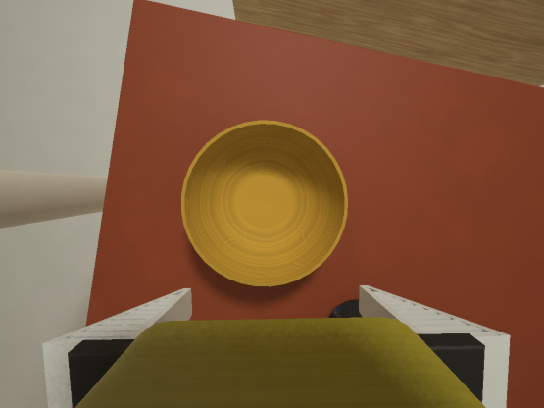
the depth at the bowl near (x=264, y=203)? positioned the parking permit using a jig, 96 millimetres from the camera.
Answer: 284 millimetres.
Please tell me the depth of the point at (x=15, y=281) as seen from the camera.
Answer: 1182 millimetres.
